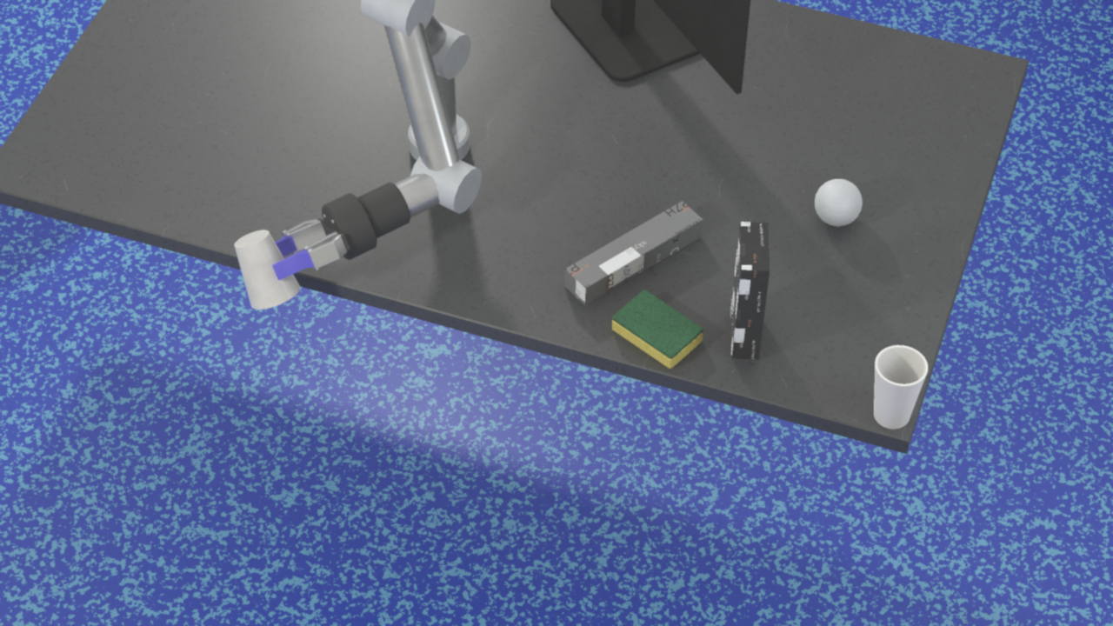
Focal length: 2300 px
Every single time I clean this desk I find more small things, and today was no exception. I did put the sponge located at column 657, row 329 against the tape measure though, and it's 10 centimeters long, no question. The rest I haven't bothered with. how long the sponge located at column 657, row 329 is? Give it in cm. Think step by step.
Actual span ~ 10.0 cm (your figure)
No estimate is needed, so the answer is 10.0 cm.
